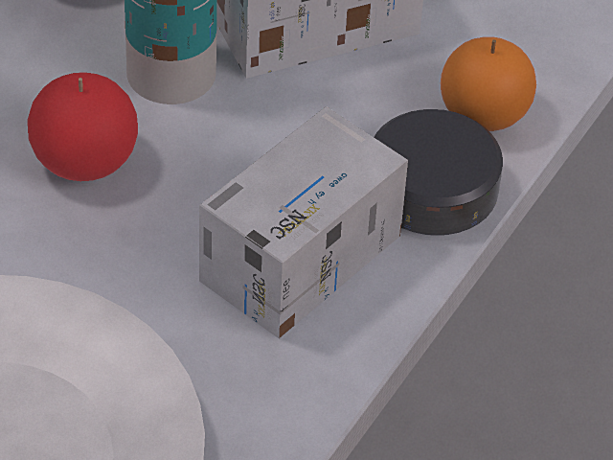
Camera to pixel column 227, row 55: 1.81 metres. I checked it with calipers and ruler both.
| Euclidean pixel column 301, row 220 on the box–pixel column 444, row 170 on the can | 0.14 metres |
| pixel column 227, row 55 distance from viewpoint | 1.81 metres |
